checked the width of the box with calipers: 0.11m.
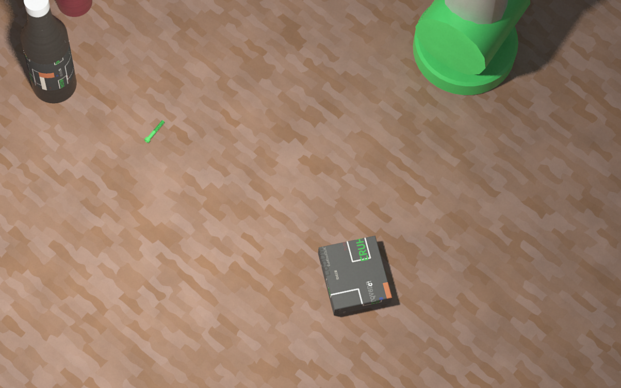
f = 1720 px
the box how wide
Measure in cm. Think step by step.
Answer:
True span ≈ 11.0 cm (from the question)
No estimate is needed, so the answer is 11.0 cm.
